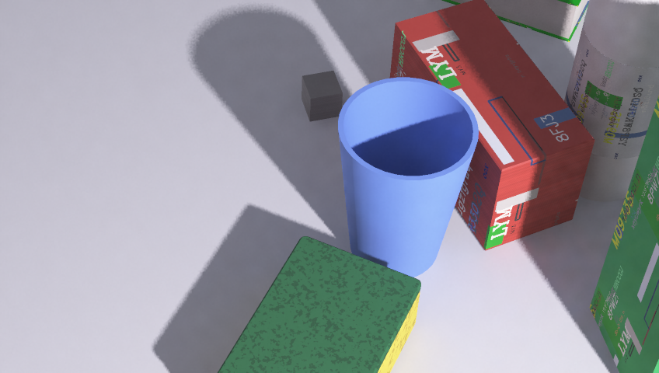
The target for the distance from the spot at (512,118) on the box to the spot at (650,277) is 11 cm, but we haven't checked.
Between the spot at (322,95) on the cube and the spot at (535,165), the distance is 16 cm.
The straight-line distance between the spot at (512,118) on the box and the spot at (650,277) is 13 cm.
